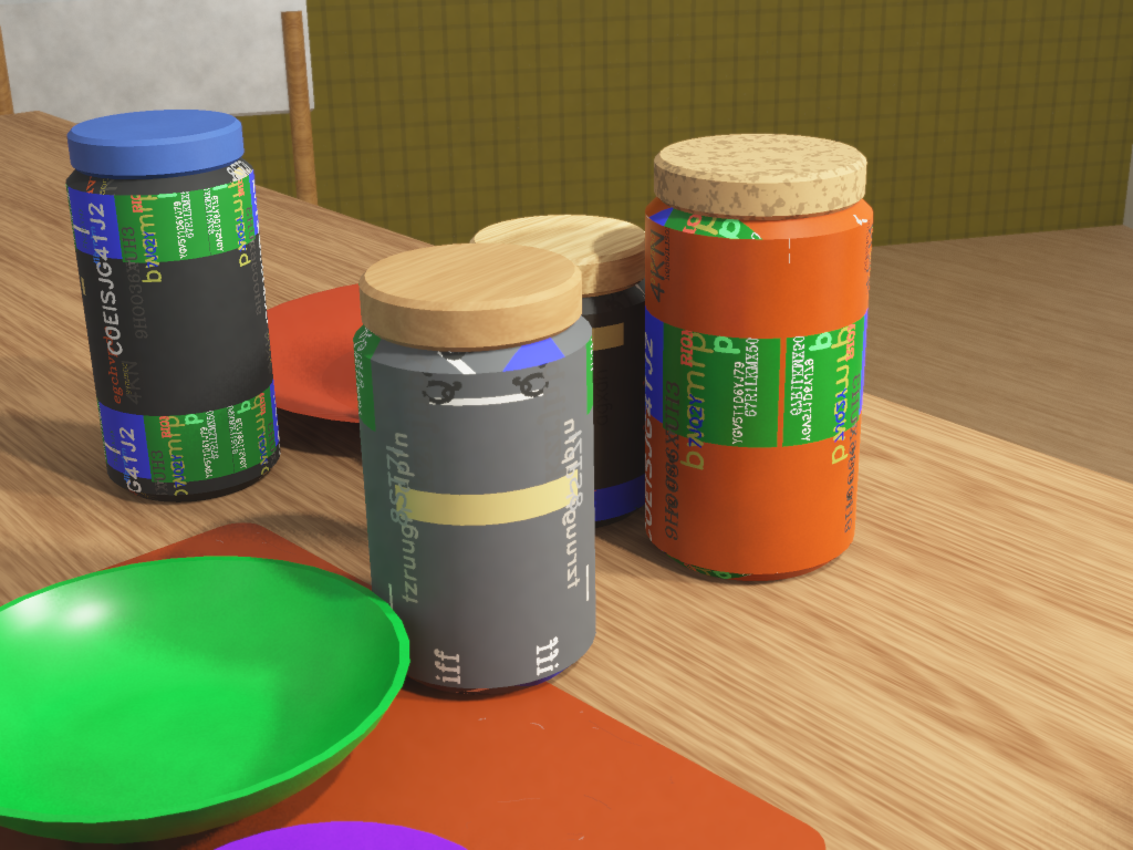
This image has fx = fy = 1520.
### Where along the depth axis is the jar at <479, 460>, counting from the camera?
44.7 centimetres

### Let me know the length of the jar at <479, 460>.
14.3 centimetres

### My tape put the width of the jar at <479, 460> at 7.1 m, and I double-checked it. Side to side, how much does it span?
It looks closer to 7.1 centimetres, so I'd double-check that 7.1 m.

